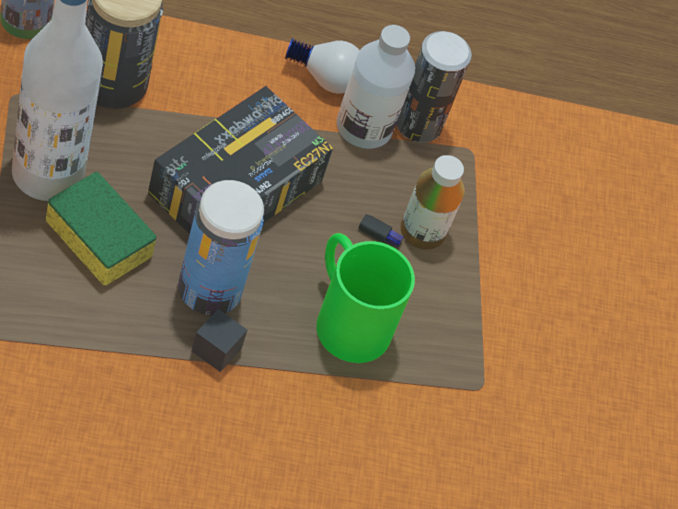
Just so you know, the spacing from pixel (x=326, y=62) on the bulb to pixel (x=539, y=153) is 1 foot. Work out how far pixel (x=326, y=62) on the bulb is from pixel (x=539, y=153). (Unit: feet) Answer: 1 foot
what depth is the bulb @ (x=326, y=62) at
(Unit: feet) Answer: 8.4 feet
